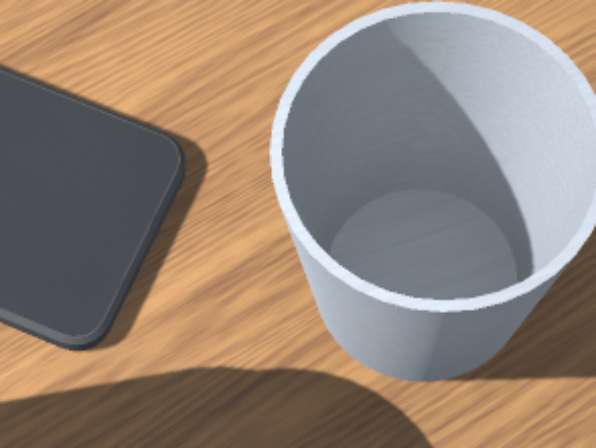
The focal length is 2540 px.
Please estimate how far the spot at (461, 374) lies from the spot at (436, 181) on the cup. The distance is about 56 mm.
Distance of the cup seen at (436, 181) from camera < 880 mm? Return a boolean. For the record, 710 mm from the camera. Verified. True
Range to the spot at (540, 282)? Depth: 615 mm.
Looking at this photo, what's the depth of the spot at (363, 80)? That's 661 mm.
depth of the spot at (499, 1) That's 742 mm.
